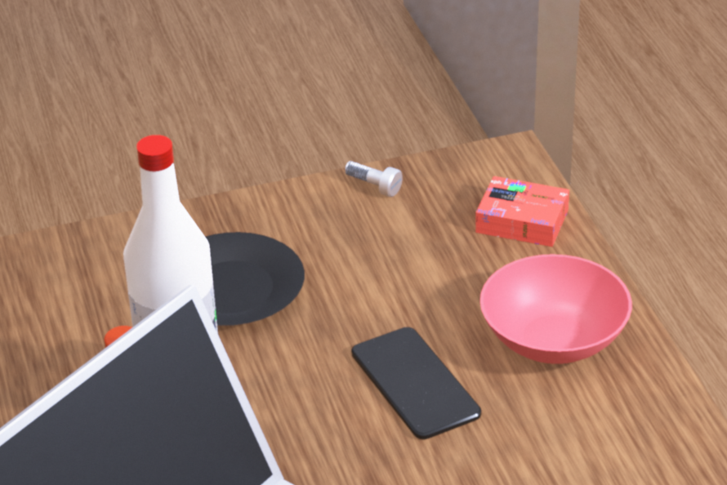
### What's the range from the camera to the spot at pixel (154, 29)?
I'd say 3.74 m.

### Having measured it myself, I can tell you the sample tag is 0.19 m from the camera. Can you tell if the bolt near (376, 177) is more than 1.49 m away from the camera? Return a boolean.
True

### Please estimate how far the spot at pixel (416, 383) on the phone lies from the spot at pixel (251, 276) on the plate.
About 0.24 m apart.

